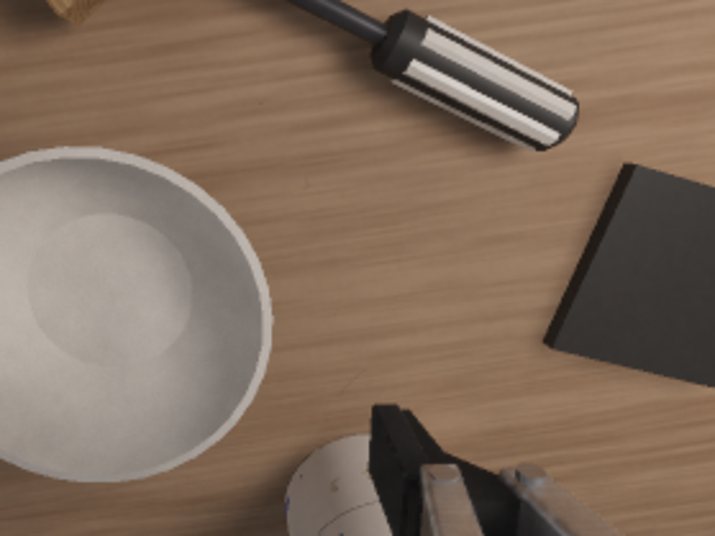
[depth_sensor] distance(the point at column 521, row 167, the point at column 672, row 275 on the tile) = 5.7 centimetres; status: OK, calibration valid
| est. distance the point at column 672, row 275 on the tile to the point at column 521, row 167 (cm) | 5.7 |
